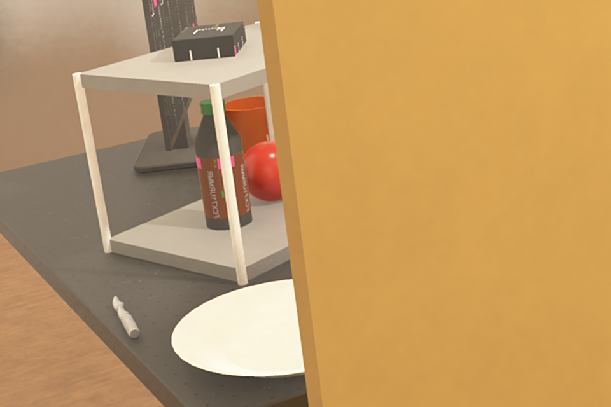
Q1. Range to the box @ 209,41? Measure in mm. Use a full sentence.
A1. Seen from the camera, the box @ 209,41 lies at a depth of 1310mm.

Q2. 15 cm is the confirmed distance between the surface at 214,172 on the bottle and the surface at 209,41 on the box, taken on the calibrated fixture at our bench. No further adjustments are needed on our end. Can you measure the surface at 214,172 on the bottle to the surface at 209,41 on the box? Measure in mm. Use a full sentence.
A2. A straight line from the surface at 214,172 on the bottle to the surface at 209,41 on the box would be 150mm long.

